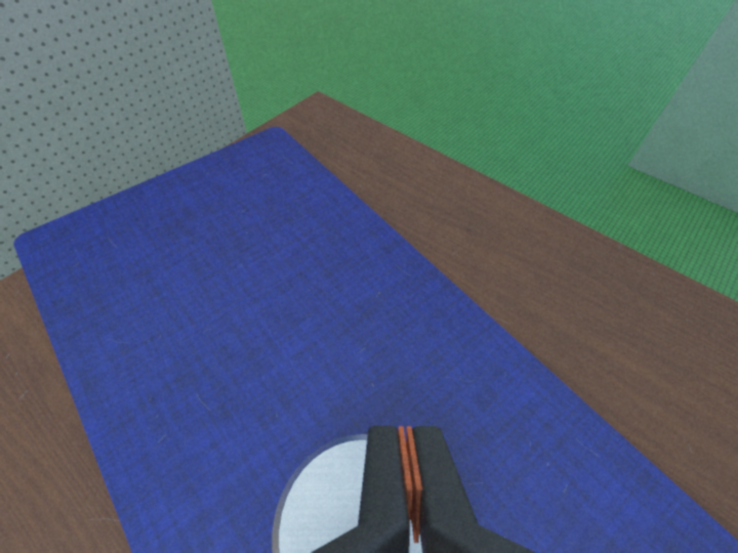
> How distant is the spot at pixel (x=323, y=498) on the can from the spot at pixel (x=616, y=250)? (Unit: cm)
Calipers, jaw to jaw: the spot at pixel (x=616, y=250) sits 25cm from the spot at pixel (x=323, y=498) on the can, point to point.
25
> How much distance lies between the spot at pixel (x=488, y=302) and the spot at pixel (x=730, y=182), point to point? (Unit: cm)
147.5
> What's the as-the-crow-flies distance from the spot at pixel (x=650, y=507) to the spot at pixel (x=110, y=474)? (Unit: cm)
25.8
